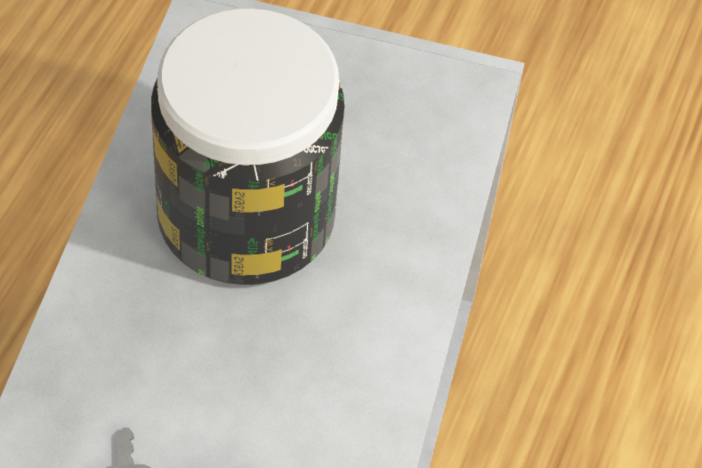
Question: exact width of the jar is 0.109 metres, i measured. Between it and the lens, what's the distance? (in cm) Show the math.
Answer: Real size = 10.9 cm (your figure)
Edges: (153, 146), (341, 146)
Apparent size = 341 - 153 = 188 px
Focal length: about 1760 px
Distance = focal length * real size / apparent size = 1760 * 10.9 / 188 = 102.0 cm
